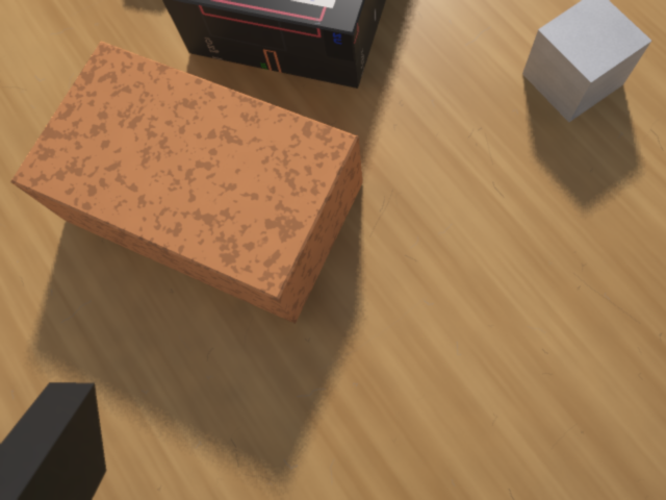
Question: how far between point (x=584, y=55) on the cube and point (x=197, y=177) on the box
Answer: My estimate is 0.151 meters.

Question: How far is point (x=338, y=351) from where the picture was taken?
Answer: It's about 0.235 meters away.

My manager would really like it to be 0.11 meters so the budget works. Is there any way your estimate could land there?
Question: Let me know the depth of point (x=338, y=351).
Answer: 0.235 meters, roughly.

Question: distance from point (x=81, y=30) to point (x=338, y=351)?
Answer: About 0.195 meters apart.

